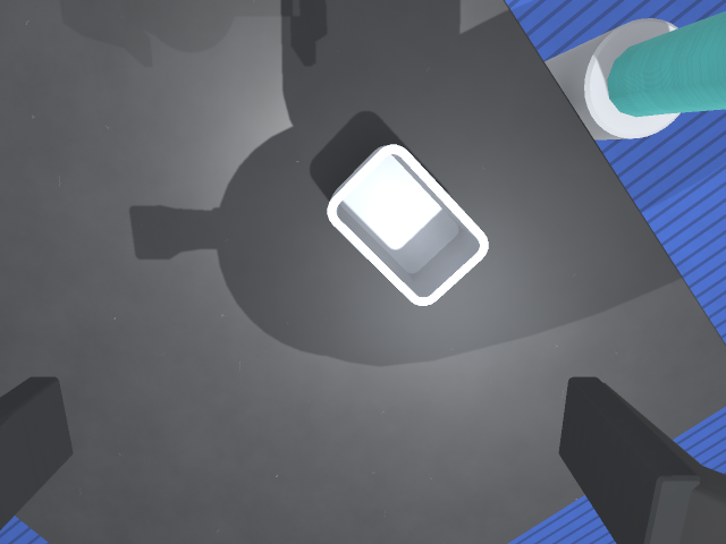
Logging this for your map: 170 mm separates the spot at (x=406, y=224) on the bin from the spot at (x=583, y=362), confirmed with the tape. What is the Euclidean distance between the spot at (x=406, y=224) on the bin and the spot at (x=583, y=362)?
170 mm.
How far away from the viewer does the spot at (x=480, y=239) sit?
254 mm.
